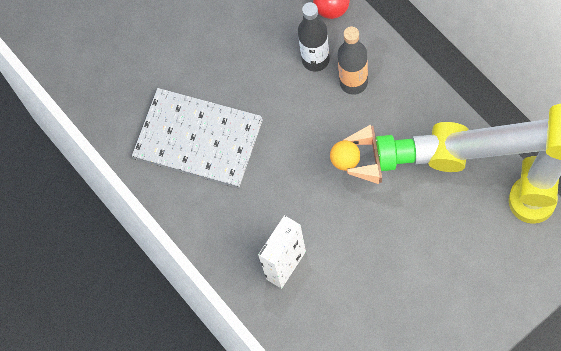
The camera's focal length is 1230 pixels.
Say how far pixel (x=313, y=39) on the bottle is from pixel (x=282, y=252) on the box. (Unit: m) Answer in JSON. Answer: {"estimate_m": 0.46}
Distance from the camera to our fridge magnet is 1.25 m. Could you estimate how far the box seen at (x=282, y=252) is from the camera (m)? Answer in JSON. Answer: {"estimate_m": 2.31}
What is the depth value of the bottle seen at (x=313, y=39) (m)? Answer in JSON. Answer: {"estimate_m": 2.49}
